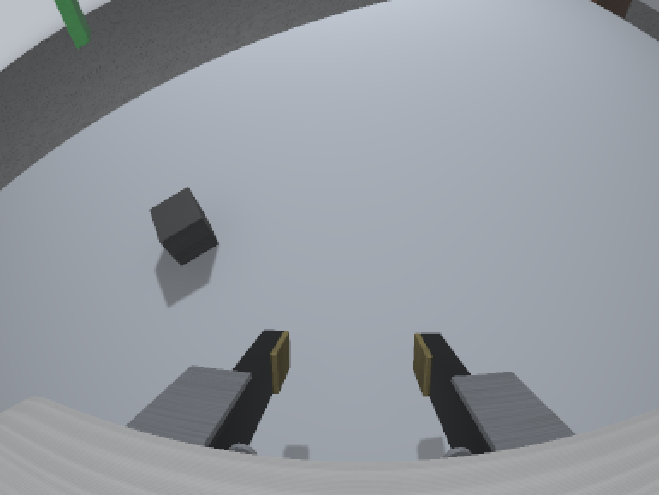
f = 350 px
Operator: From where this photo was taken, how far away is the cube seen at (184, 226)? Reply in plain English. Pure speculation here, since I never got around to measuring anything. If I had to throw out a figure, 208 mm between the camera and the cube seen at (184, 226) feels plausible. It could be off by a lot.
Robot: The depth of the cube seen at (184, 226) is 183 mm.
